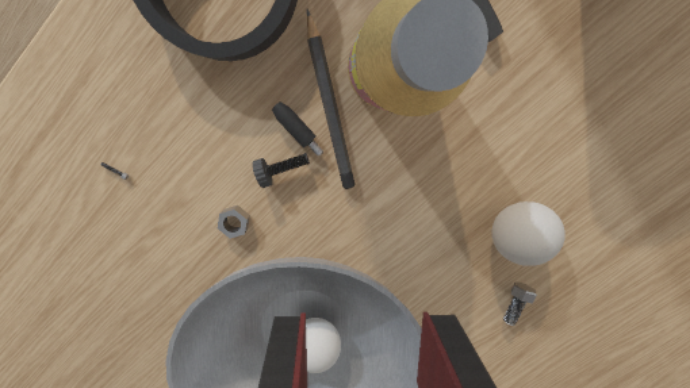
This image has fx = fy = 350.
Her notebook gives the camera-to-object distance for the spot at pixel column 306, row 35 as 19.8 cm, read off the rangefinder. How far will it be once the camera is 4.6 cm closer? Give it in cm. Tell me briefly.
Going by the figure you gave, it's 15.2 cm.
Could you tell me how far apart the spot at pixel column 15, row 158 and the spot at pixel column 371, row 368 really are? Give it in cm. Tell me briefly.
It comes to 26.5 cm.
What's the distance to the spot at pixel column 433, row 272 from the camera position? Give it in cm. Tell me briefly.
The camera is 24.2 cm from the spot at pixel column 433, row 272.
